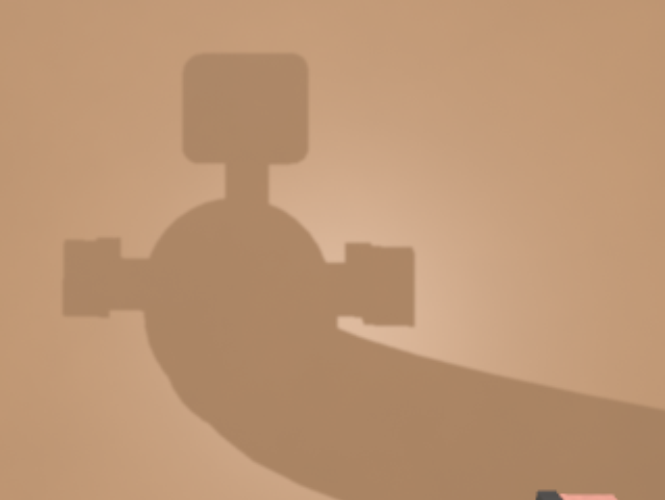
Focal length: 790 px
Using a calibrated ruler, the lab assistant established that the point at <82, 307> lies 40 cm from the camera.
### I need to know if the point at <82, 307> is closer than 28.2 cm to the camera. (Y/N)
N

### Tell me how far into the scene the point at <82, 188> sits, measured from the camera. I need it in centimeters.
39.9

